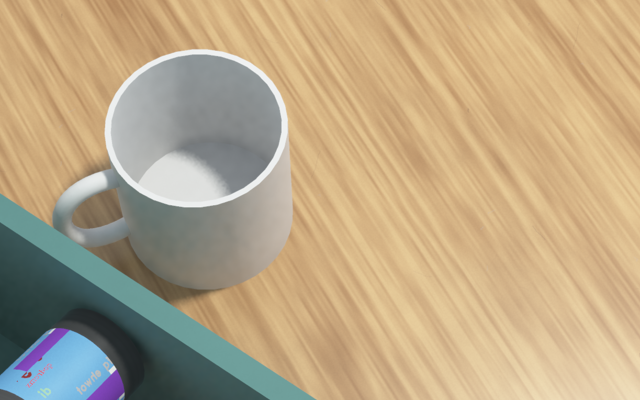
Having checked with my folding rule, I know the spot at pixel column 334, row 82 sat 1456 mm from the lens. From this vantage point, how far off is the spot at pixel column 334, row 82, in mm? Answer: 1456 mm
